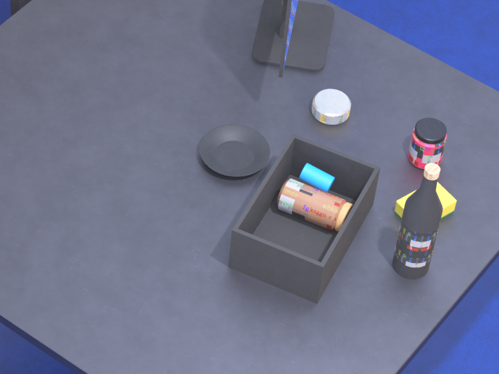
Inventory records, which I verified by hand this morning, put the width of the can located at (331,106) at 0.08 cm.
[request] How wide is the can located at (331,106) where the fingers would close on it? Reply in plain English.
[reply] That 0.08 cm doesn't fit this picture. I'd estimate 0.08 meters.
